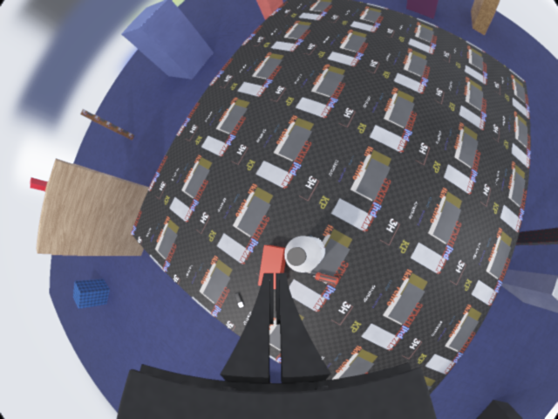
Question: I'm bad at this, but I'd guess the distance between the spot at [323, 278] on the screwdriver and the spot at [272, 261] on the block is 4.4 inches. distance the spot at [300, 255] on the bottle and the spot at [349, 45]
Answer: about 28.5 inches

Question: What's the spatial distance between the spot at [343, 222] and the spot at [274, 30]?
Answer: about 31.7 inches

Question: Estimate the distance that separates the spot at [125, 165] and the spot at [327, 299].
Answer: about 101.6 inches

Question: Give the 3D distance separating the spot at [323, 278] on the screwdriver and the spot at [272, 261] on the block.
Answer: about 5.1 inches

